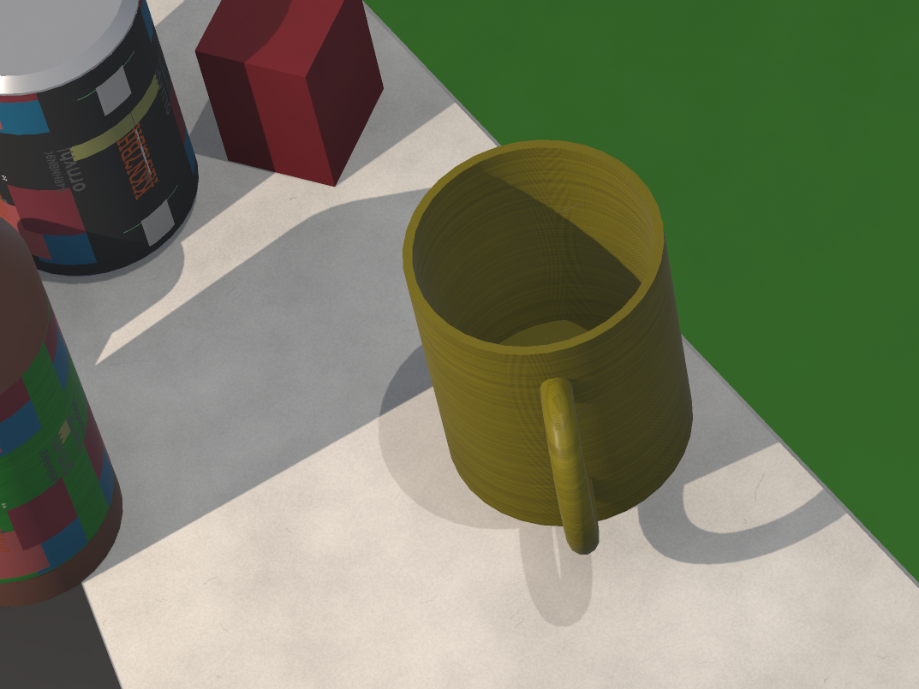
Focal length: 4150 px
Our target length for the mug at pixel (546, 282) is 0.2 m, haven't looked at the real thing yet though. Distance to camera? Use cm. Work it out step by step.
Actual span: about 12.6 cm
Opposite edges: (507, 145), (601, 519)
Apparent span = sqrt((601 - 507)^2 + (519 - 145)^2) = 386 px
Depth = focal length * actual span / apparent span = 4150 * 12.6 / 386 = 135.5 cm
